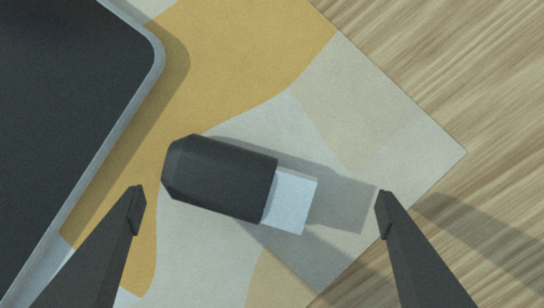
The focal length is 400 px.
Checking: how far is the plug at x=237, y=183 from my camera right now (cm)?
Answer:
14.3 cm
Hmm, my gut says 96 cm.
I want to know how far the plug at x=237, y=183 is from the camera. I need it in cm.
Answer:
14.3 cm
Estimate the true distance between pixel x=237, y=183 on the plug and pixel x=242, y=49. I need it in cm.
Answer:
5.3 cm
